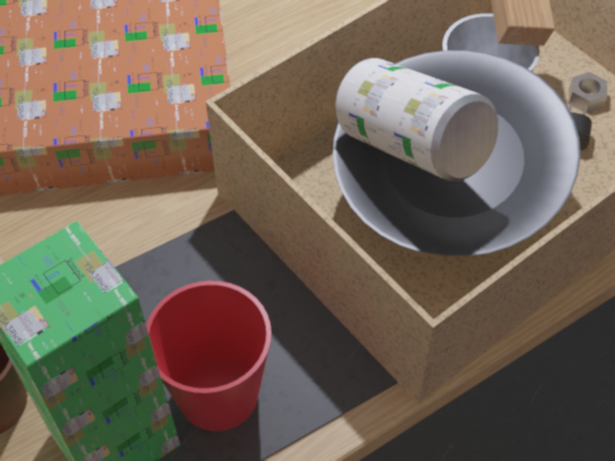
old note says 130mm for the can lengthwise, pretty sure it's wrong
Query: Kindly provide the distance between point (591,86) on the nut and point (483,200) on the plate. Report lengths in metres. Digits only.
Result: 0.22
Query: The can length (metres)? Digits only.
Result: 0.132
